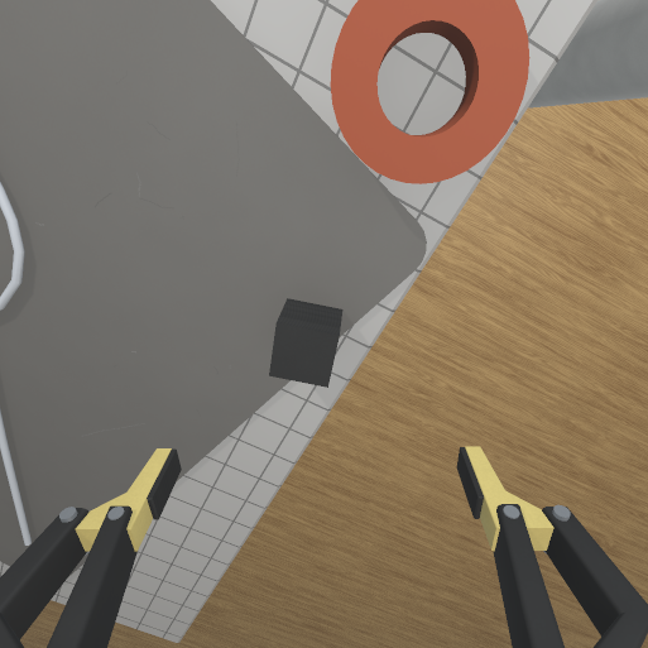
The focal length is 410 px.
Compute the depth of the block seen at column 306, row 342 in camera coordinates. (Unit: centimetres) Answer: 16.7 cm
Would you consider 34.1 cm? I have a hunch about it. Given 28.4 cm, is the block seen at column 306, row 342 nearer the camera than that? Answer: Yes
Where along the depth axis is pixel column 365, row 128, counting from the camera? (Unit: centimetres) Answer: 13.9 cm
